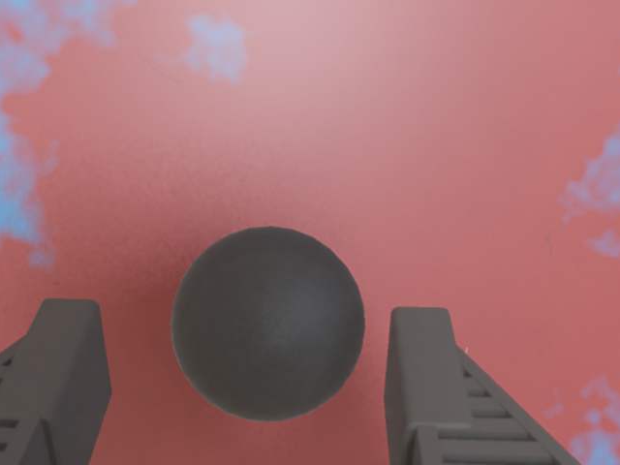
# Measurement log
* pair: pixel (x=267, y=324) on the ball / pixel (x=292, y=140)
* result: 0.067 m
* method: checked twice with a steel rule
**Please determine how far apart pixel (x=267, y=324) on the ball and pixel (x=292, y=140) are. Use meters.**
0.067 m

